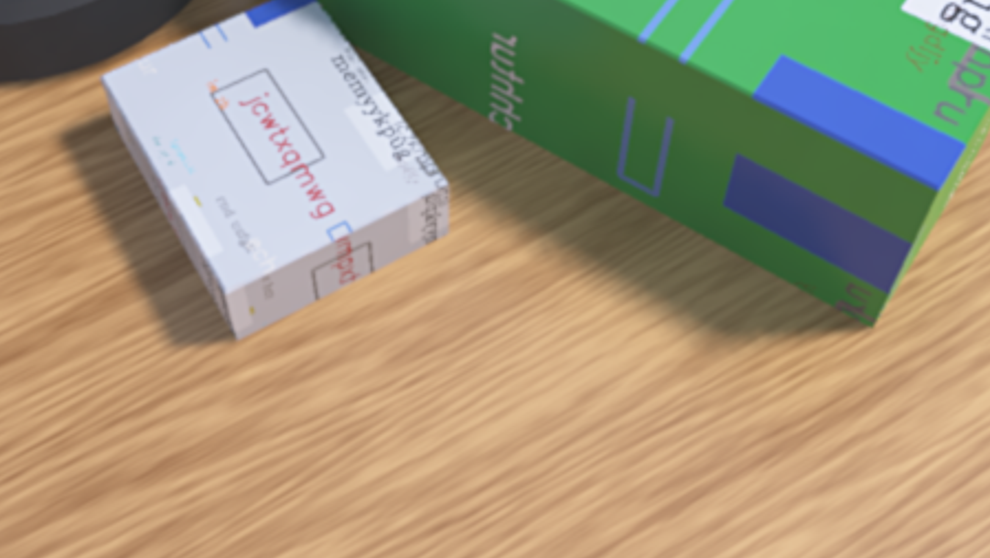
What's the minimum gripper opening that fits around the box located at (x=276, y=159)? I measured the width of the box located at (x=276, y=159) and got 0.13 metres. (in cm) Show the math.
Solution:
Physical size = 13.0 cm (given)
There's nothing to calculate: the width is 13.0 cm.
